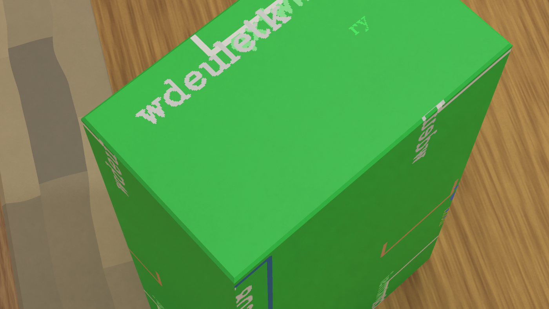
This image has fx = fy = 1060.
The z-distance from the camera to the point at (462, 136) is 29.8 cm.
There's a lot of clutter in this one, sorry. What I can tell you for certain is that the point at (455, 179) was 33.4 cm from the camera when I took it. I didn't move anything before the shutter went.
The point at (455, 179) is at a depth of 33.4 cm.
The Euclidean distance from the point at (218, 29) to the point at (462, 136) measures 7.9 cm.
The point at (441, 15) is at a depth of 26.7 cm.
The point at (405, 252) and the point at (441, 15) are 11.8 cm apart.
